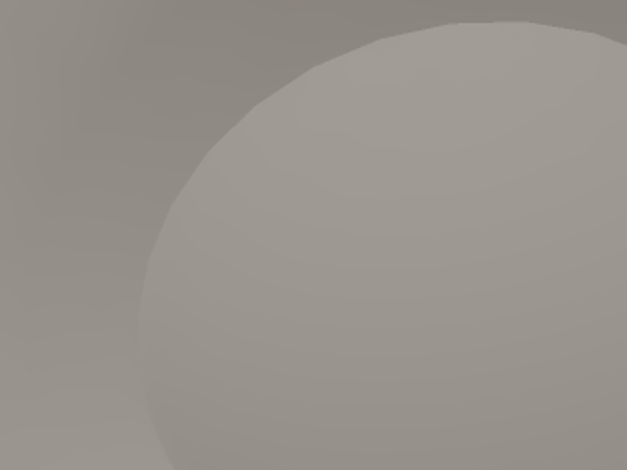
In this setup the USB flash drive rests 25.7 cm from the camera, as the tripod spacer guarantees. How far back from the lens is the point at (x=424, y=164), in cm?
11.8 cm
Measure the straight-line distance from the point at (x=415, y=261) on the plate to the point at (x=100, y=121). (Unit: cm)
5.9 cm
